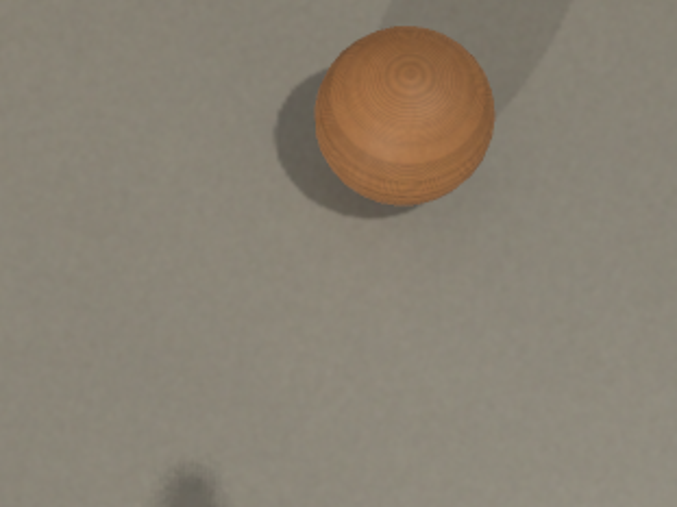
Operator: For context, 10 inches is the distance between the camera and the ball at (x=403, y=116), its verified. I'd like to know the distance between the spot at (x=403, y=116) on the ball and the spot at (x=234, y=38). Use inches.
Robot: 2.7
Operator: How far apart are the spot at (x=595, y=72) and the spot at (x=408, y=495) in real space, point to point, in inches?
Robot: 4.6
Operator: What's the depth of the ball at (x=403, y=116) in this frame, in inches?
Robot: 10
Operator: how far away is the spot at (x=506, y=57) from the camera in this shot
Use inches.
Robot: 11.9
